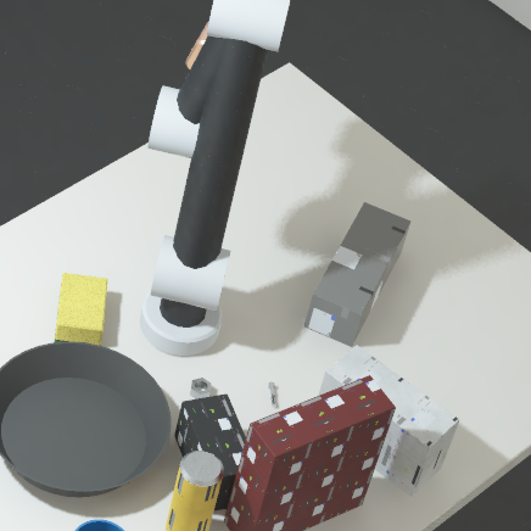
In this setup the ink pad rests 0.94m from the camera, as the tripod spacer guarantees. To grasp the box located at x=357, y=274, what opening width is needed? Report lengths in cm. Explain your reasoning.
Depth ≈ 288.0 cm
Opposite edges: (332, 260), (382, 287)
Size in pixels = √((382 − 332)² + (287 − 260)²) = 57 px
Focal length ≈ 2120 px
Real size = depth × size in pixels / focal length = 288.0 × 57 / 2120 = 7.7 cm
